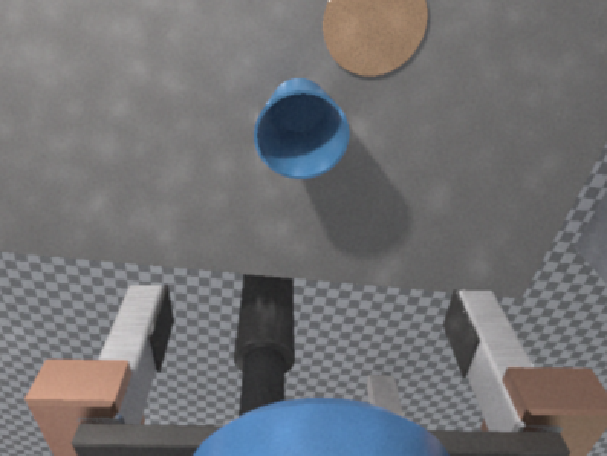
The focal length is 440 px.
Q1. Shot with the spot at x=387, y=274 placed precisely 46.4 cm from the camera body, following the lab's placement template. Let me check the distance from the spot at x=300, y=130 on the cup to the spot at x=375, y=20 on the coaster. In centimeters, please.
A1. It comes to 10 cm.

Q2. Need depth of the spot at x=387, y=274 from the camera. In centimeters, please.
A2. The camera is 46.4 cm from the spot at x=387, y=274.

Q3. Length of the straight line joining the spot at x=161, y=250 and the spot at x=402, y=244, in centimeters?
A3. Straight line: 23.9 cm.

